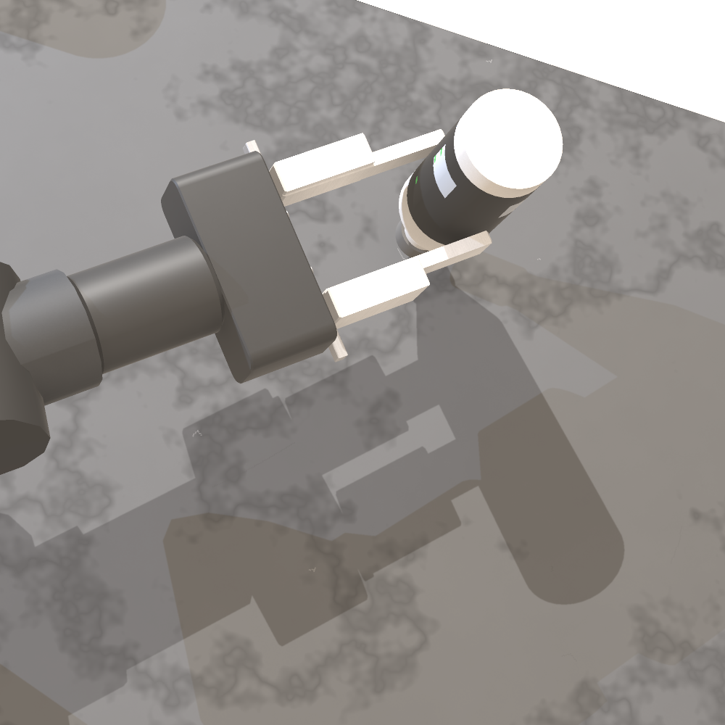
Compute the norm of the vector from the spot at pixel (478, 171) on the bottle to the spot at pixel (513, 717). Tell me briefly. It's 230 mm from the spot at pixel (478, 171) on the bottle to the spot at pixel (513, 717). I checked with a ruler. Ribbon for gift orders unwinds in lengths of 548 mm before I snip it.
230 mm

